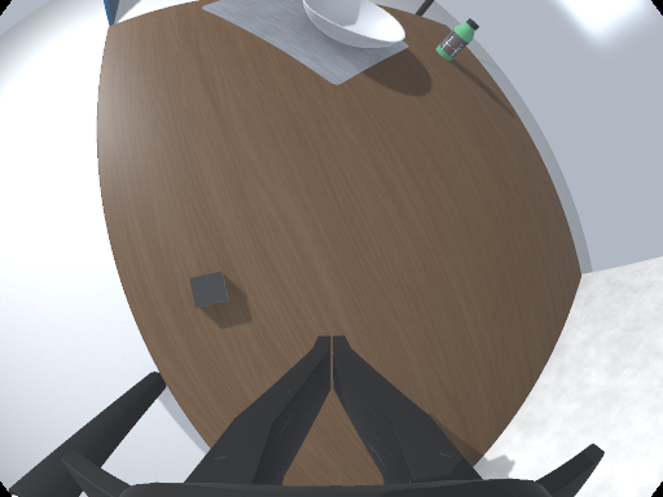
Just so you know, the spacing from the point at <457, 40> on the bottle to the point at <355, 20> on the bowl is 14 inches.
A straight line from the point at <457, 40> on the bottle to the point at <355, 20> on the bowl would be 14 inches long.
